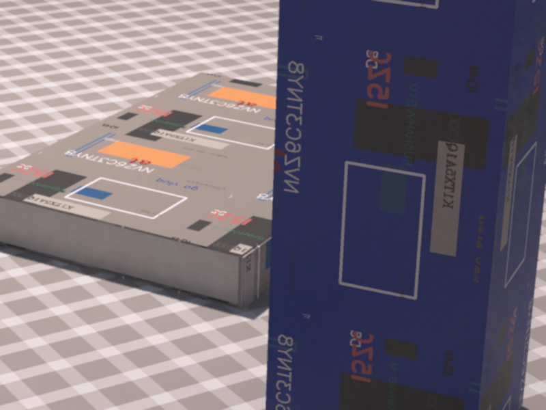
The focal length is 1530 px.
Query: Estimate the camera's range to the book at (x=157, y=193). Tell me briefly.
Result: About 646 millimetres from the camera.
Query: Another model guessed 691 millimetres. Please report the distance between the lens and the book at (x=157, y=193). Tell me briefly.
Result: 646 millimetres.
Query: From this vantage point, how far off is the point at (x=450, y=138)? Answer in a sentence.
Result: The camera is 440 millimetres from the point at (x=450, y=138).
